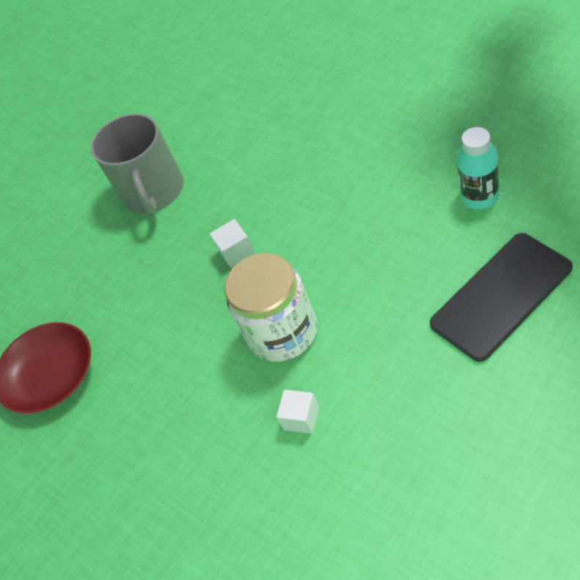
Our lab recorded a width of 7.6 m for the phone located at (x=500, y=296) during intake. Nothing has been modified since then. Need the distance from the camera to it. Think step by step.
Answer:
7.6 m can't be right, so I'll go by the picture.
True size ~ 7.6 cm
Endpoints: (477, 271), (526, 318)
Size in the image = sqrt((526 - 477)**2 + (318 - 271)**2) = 68 px
Focal length ~ 800 px
Depth = focal length * true size / size in the image = 800 * 7.6 / 68 = 89.4 cm
